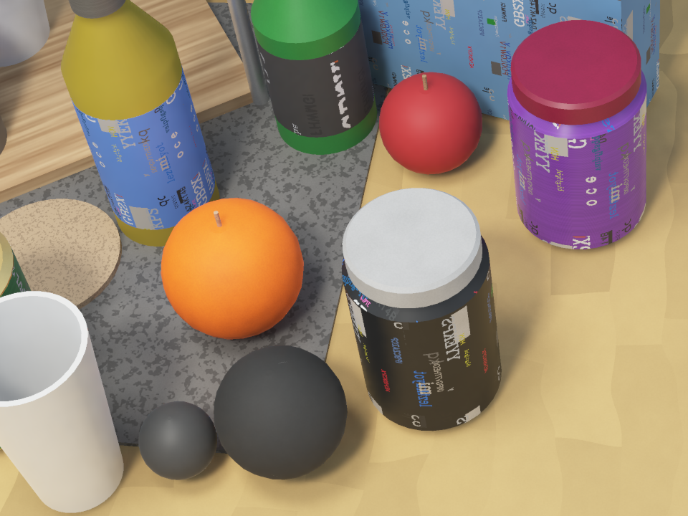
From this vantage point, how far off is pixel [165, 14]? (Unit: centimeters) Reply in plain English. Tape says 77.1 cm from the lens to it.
Using the given value, 77.1 cm.
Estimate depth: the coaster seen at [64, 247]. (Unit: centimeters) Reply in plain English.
That's 68.6 cm.
